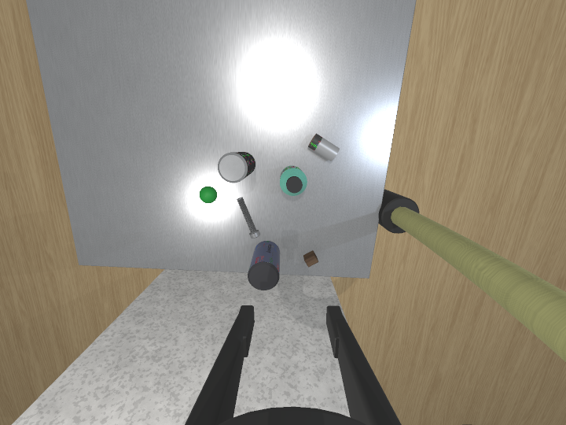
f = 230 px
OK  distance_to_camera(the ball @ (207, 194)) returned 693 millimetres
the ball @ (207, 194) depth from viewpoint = 693 millimetres.
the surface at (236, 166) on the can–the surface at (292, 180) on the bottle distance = 141 millimetres.
